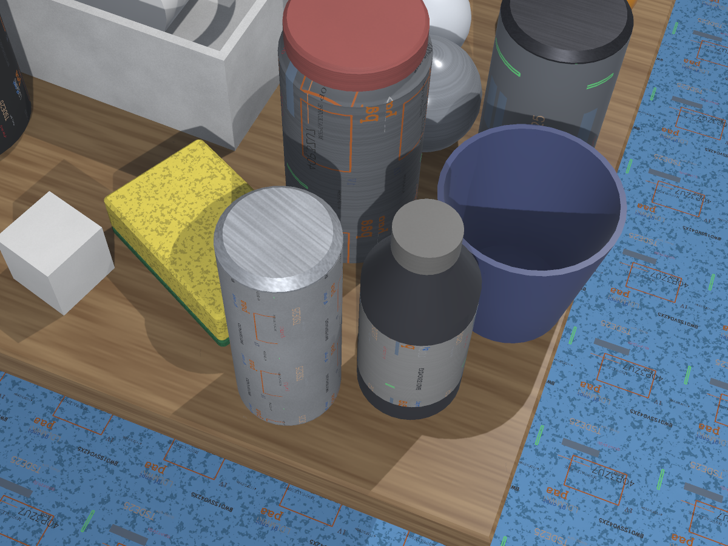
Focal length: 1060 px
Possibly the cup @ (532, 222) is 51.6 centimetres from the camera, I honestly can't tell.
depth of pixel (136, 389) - 53.9 centimetres
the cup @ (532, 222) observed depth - 57.1 centimetres
